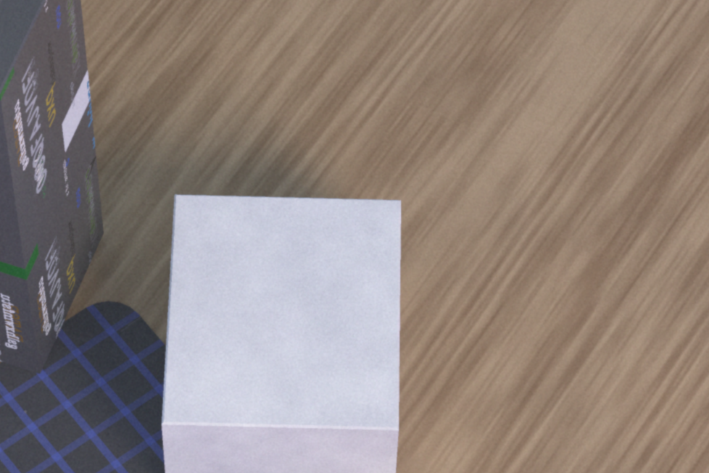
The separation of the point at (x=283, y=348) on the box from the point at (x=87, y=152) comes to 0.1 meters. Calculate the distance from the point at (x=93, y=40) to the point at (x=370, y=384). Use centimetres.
21.4 cm
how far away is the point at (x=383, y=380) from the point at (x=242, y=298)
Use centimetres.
5.7 cm
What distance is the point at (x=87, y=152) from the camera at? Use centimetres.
105.6 cm
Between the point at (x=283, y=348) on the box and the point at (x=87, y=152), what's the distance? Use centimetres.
10 cm
